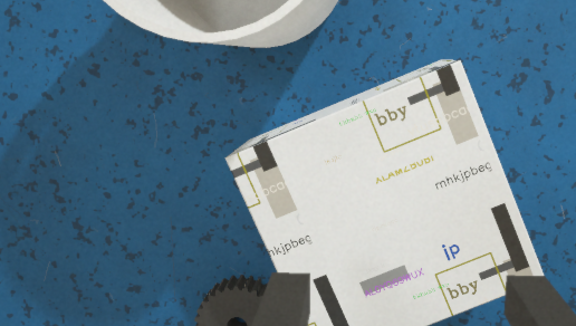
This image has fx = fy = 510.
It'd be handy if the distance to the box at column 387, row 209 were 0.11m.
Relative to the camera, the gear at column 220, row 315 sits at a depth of 0.286m.
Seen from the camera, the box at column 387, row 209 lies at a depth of 0.223m.
